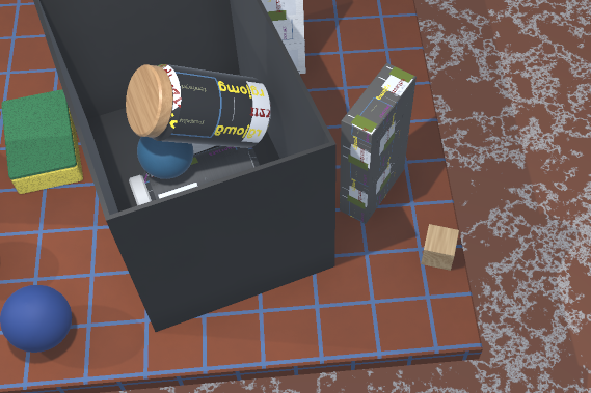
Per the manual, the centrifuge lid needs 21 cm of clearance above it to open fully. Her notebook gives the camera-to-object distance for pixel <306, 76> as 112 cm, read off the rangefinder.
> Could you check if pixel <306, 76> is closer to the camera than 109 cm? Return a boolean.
False
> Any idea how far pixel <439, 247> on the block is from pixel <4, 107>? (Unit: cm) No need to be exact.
Approximately 56 cm
